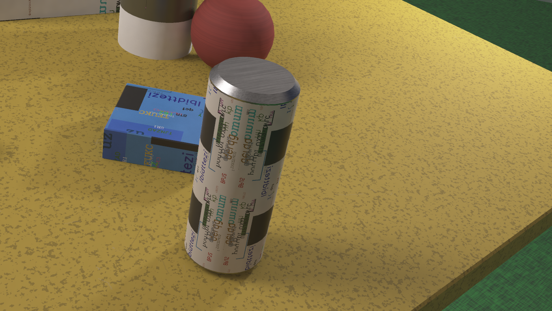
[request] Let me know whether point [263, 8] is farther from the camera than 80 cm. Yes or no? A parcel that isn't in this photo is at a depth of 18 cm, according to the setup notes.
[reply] no
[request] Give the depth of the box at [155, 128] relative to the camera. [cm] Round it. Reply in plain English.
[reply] Seen from the camera, the box at [155, 128] lies at a depth of 52 cm.
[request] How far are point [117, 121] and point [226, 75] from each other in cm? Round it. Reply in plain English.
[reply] A straight line from point [117, 121] to point [226, 75] would be 17 cm long.
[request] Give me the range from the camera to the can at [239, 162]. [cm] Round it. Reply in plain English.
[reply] The can at [239, 162] is at a depth of 39 cm.
